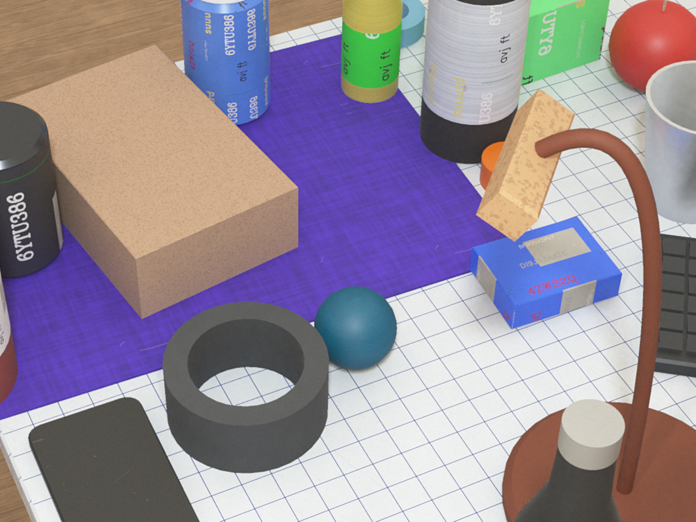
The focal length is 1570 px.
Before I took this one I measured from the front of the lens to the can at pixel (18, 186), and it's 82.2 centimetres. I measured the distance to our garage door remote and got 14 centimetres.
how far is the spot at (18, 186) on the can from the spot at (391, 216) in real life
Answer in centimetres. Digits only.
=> 21.7
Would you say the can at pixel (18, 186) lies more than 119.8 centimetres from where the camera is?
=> no
